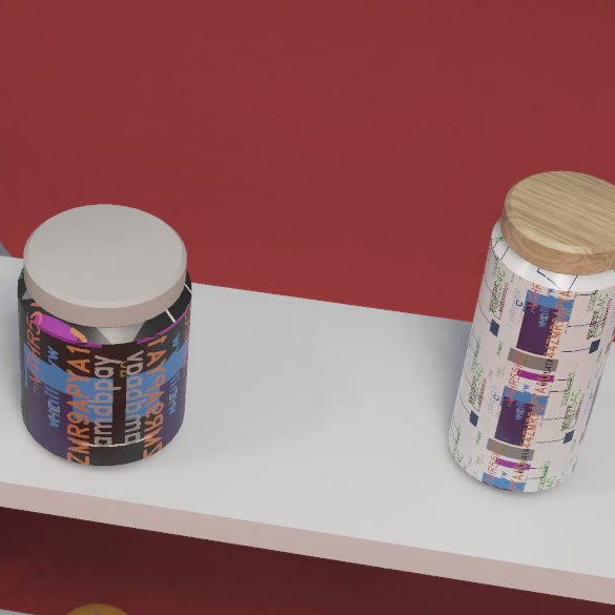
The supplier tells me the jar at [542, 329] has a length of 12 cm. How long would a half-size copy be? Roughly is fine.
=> 6 cm.
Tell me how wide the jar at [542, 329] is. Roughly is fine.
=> 5 cm.
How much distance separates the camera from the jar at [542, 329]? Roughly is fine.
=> 57 cm.
